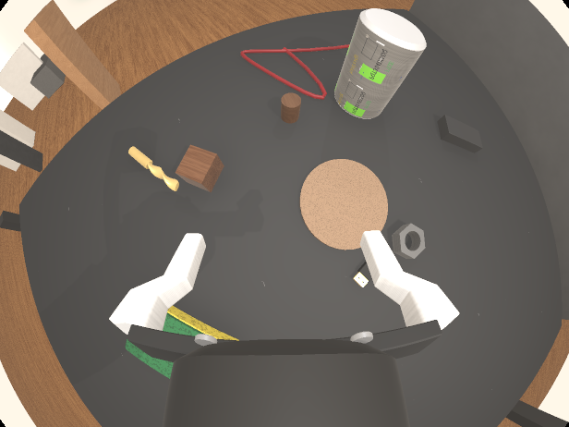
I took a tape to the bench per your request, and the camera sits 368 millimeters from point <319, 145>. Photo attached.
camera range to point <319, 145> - 368 millimeters
